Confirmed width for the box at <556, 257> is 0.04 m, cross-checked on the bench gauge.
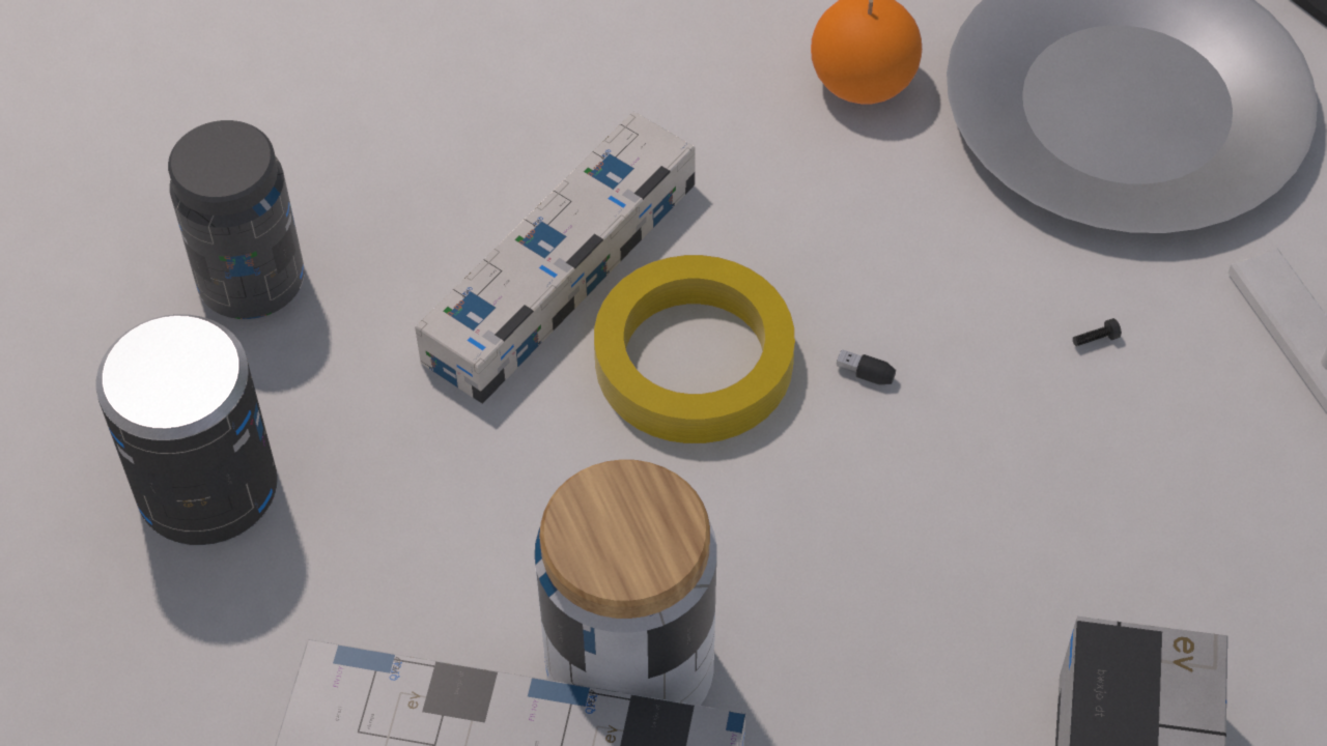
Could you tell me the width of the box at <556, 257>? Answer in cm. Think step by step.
Physical size = 4.0 cm (as stated)
No estimate is needed, so the answer is 4.0 cm.
